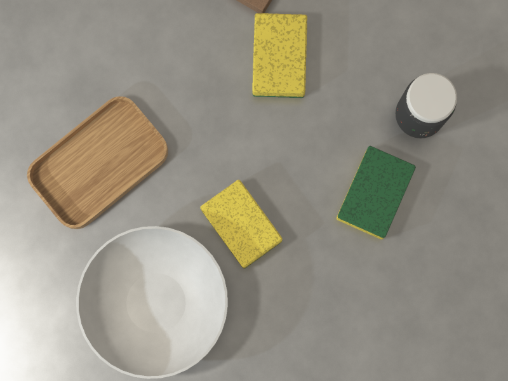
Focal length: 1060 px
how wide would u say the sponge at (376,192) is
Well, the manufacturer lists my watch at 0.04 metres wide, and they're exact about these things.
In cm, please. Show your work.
Depth ≈ 134.8 cm
Edges: (352, 182), (399, 203)
Size in pixels = √((399 - 352)² + (203 - 182)²) = 51 px
Real size = depth × size in pixels / focal length = 134.8 × 51 / 1060 = 6.5 cm
